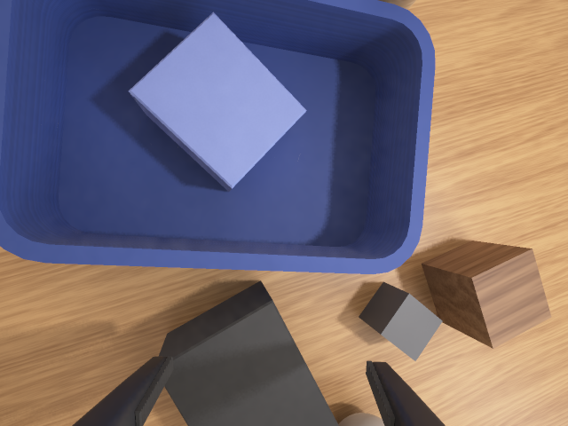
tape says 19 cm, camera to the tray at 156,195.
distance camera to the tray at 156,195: 19 cm
